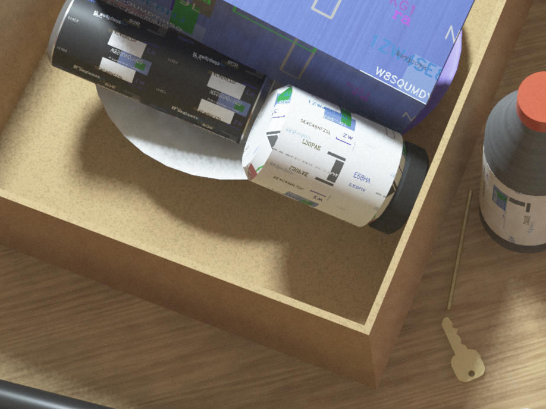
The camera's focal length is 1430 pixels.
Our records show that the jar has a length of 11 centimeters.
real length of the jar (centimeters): 11
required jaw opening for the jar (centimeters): 6.2
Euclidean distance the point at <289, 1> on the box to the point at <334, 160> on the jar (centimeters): 9.8
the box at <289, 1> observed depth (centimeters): 84.2
